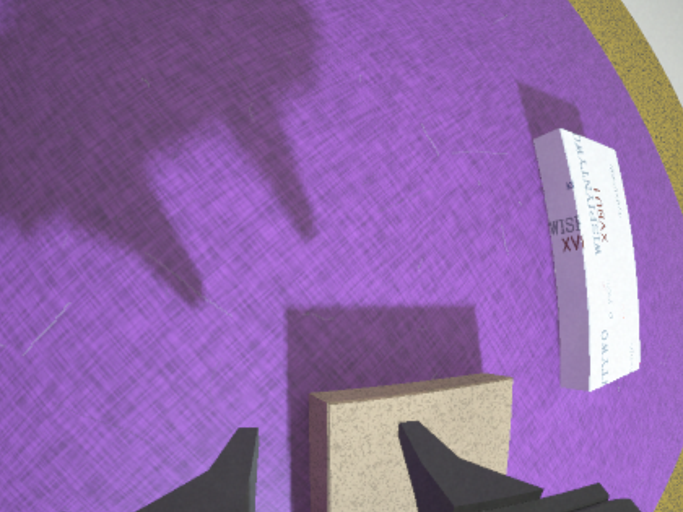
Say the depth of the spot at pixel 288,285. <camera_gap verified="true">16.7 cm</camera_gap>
Using the given value, 16.7 cm.
